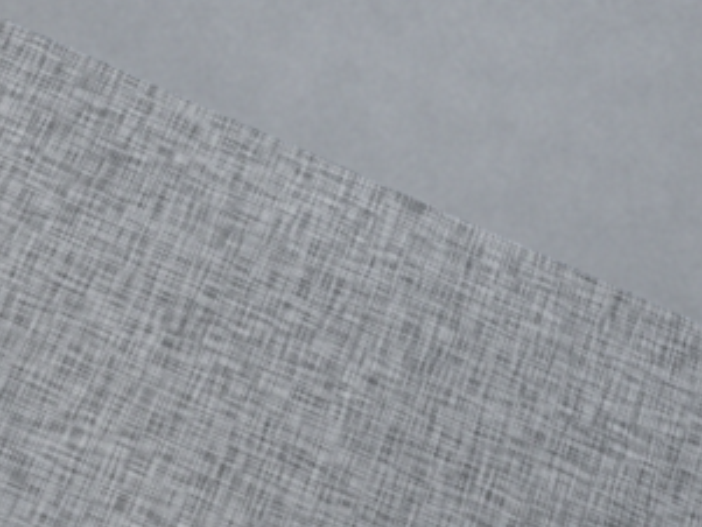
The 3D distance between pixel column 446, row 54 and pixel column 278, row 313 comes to 102.2 centimetres.
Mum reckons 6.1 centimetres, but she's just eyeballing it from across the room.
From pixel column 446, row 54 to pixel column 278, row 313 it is 102.2 centimetres.
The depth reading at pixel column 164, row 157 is 42.8 centimetres.
